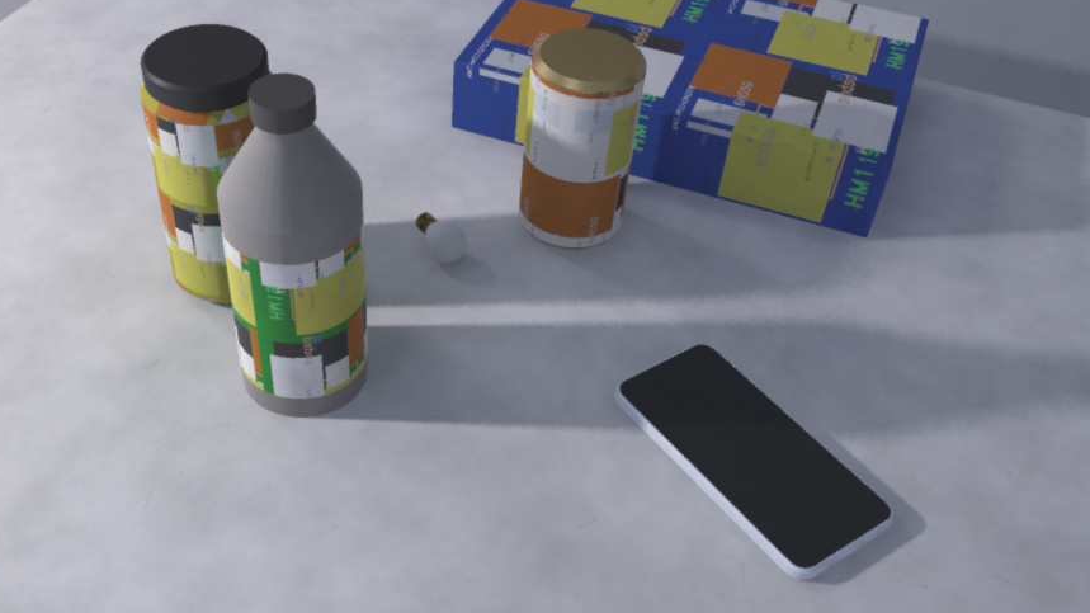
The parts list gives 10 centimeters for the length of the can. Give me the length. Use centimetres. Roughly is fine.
10 centimeters
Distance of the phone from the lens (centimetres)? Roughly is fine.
46 centimeters
